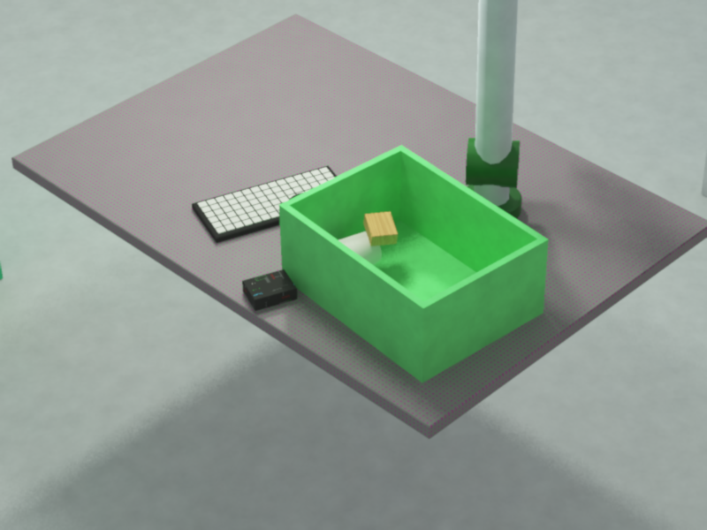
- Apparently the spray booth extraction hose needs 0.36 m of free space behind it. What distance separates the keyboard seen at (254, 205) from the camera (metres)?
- 3.65 m.
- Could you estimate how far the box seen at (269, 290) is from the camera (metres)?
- 3.42 m.
